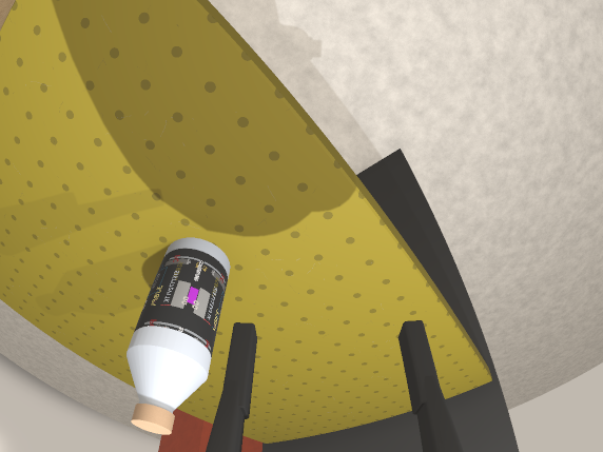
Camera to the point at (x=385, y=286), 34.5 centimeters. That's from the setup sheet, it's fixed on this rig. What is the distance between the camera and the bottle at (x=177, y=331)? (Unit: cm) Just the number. 22.9
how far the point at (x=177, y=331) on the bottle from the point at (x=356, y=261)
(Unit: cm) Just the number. 17.6
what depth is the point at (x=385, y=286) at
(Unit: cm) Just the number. 34.5
